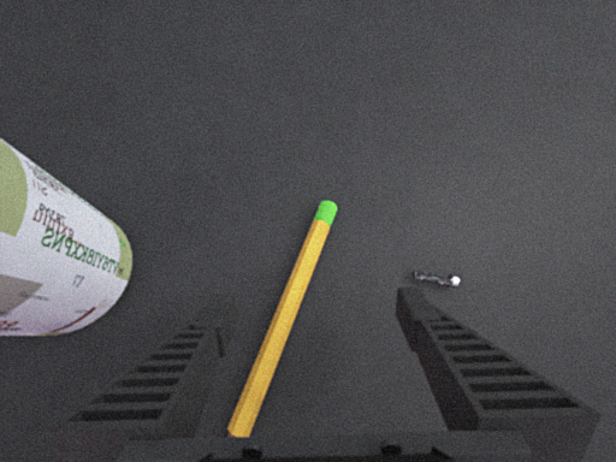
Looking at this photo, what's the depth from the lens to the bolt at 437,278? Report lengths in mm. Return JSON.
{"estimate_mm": 183}
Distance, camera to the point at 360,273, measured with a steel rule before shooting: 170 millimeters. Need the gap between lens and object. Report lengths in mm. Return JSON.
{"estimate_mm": 170}
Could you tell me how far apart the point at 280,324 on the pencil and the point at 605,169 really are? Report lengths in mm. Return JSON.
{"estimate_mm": 262}
